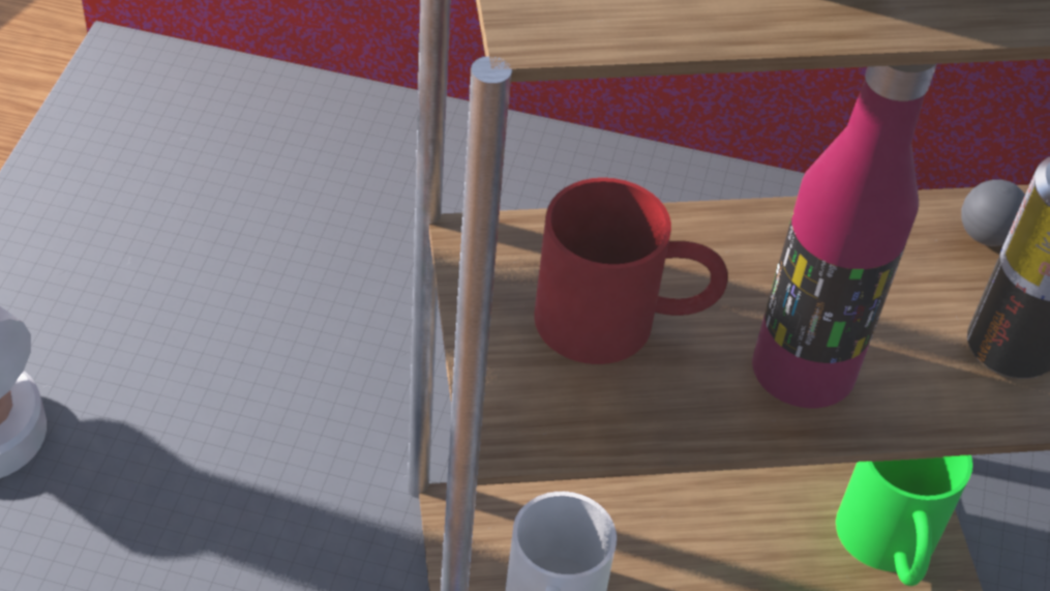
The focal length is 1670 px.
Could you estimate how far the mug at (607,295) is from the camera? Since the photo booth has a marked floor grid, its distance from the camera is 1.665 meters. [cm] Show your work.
Depth = 166.5 cm, as given
No estimate is needed, so the answer is 166.5 cm.
